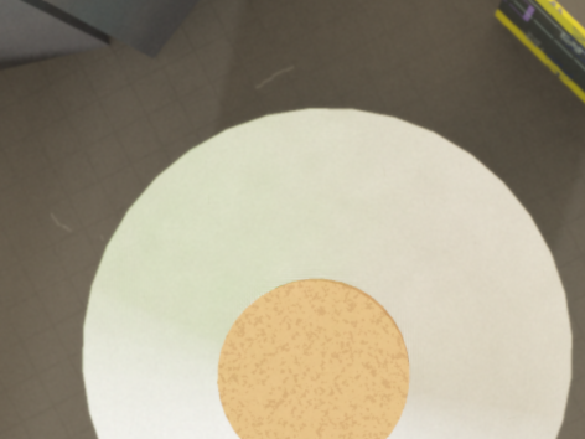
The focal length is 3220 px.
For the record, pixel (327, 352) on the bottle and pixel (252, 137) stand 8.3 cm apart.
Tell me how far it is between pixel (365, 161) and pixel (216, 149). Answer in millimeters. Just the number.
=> 30
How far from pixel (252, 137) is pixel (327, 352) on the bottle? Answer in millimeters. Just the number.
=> 83
